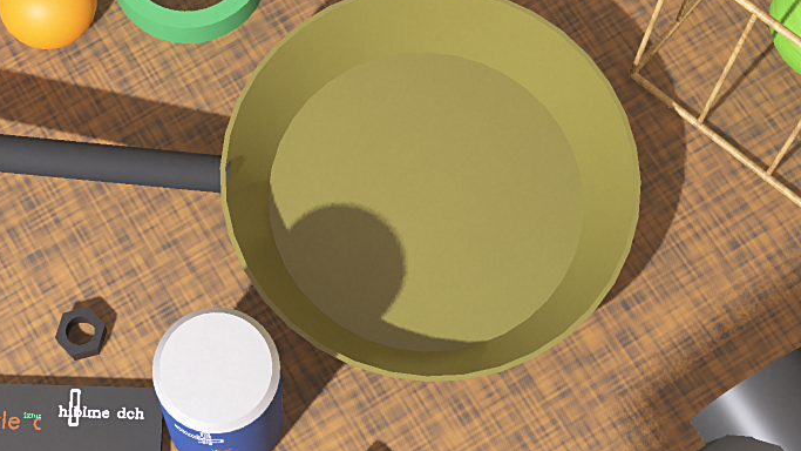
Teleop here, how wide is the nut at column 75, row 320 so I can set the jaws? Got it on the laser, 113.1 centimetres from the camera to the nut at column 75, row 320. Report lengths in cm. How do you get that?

Depth = 113.1 cm (from the question)
Edges: (56, 340), (105, 327)
Span in the image = sqrt((105 - 56)**2 + (340 - 327)**2) = 51 px
Focal length ~ 1970 px
Physical span = depth * span in the image / focal length = 113.1 * 51 / 1970 = 2.9 cm
